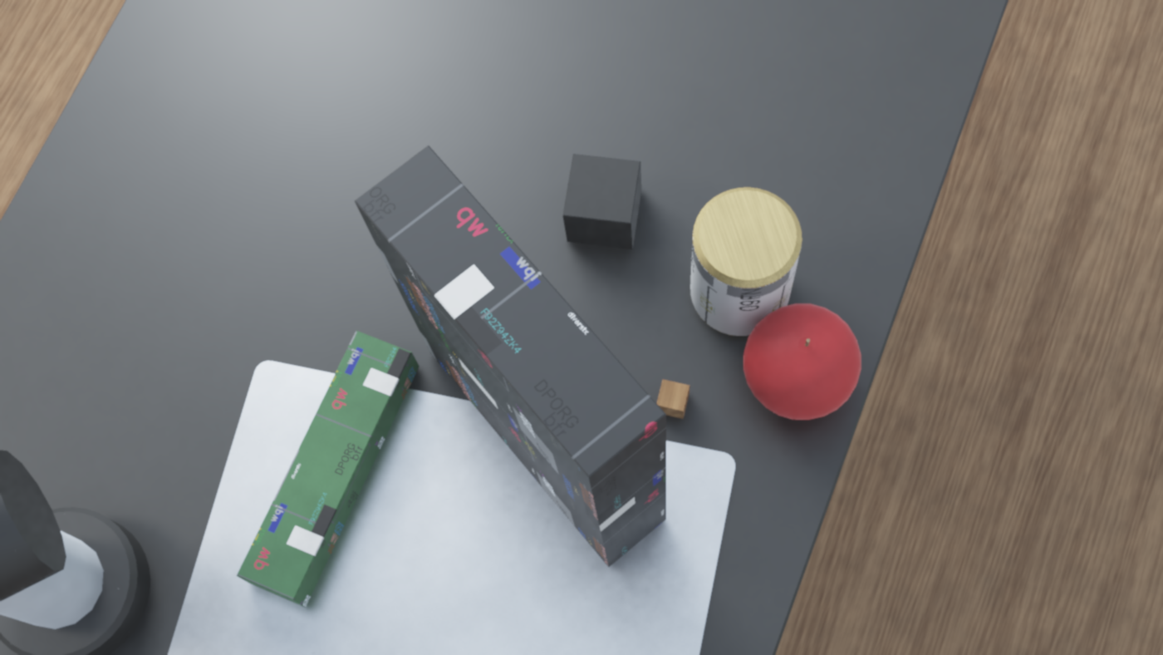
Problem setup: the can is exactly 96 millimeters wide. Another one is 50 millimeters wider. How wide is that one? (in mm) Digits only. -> 146
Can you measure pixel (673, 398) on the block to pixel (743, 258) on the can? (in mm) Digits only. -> 170
